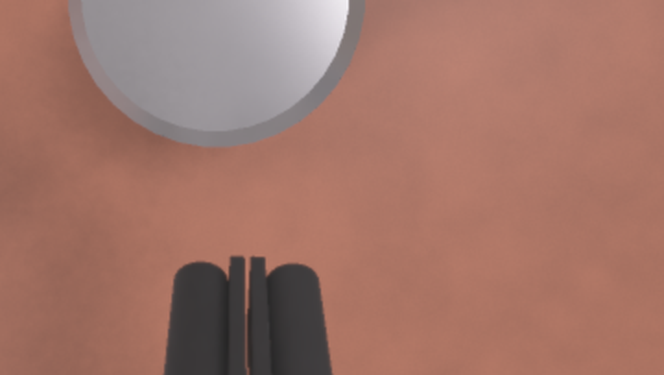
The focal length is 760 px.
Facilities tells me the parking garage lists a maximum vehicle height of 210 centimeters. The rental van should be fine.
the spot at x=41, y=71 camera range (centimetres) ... 27.7
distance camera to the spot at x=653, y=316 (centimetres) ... 31
